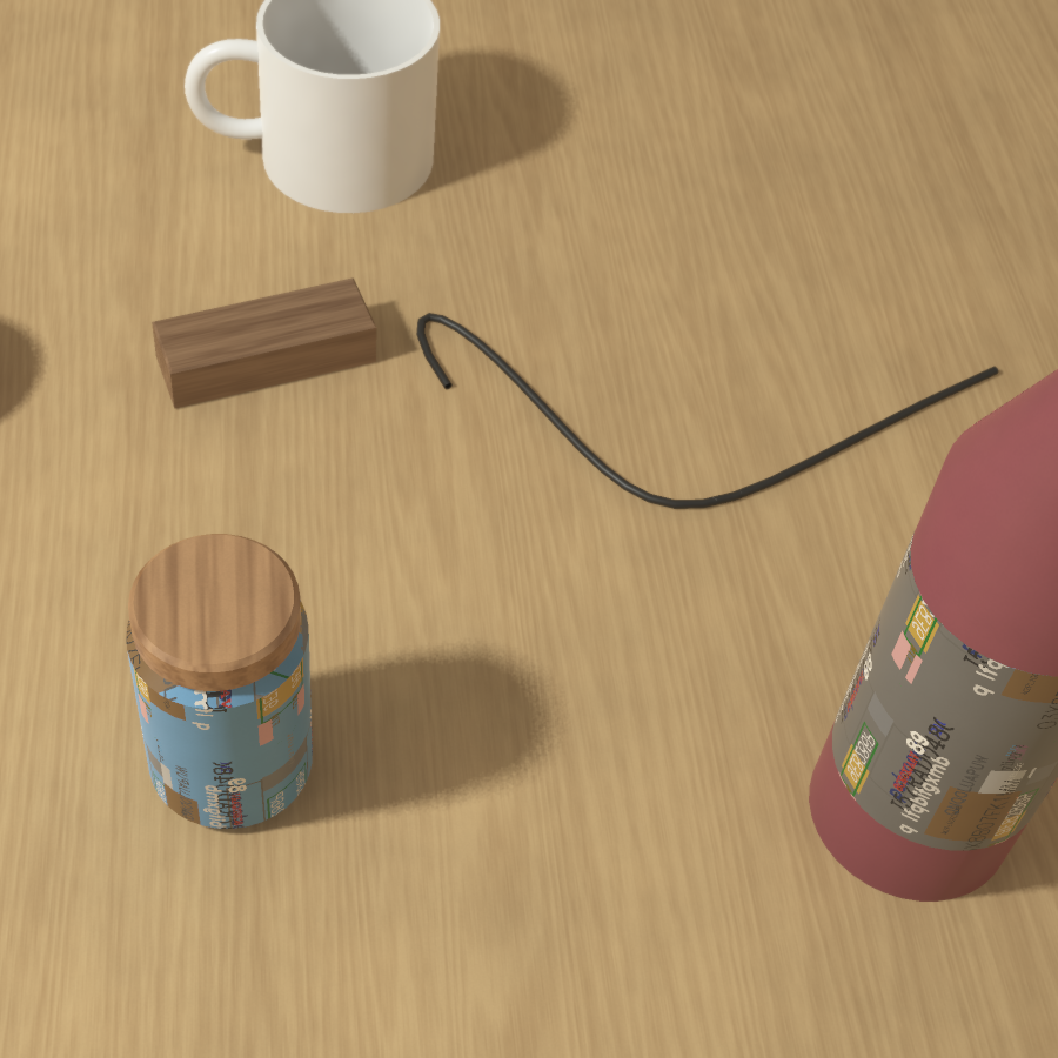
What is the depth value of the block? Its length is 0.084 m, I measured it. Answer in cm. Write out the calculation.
Physical size ≈ 8.4 cm (from the question)
Opposite edges: (159, 366), (370, 317)
Size in the image = √((370 − 159)² + (366 − 317)²) = 217 px
Focal length ≈ 1700 px
Distance = focal length × physical size ÷ size in the image = 1700 × 8.4 ÷ 217 = 65.8 cm
